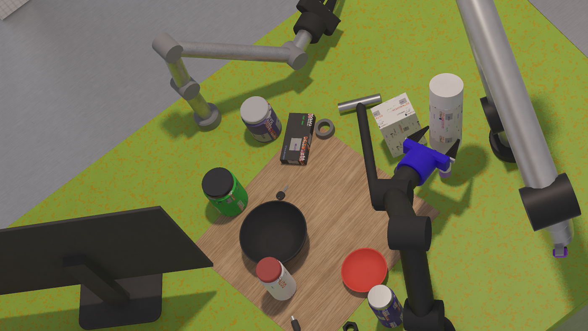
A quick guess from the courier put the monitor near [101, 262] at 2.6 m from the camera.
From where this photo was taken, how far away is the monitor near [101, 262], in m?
about 2.89 m

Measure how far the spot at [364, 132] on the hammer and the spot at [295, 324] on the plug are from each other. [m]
about 0.52 m

